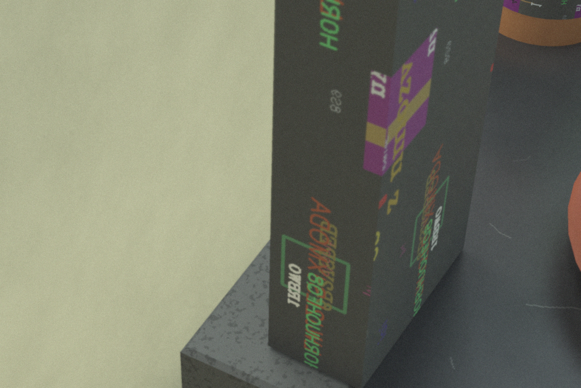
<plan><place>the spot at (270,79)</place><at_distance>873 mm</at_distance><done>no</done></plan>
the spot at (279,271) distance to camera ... 431 mm
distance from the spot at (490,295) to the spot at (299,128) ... 134 mm
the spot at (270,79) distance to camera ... 1155 mm
